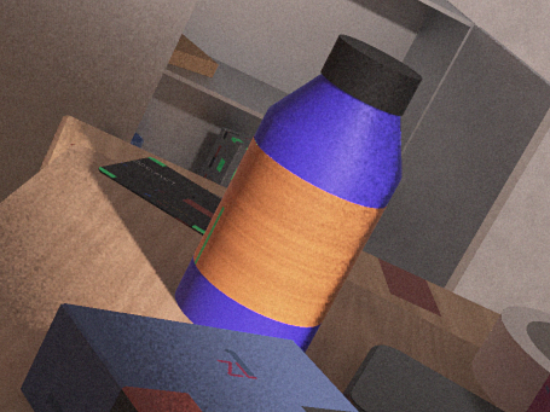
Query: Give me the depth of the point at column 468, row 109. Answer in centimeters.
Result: 183.4 cm
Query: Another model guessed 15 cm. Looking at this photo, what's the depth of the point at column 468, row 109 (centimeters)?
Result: 183.4 cm
